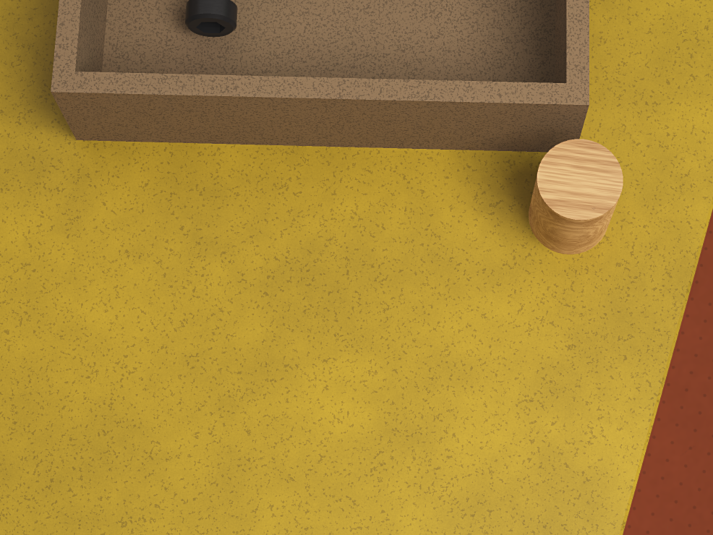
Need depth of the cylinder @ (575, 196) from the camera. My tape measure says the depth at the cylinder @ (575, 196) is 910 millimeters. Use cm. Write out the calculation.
Depth ≈ 91.0 cm (as stated)
No estimate is needed, so the answer is 91.0 cm.
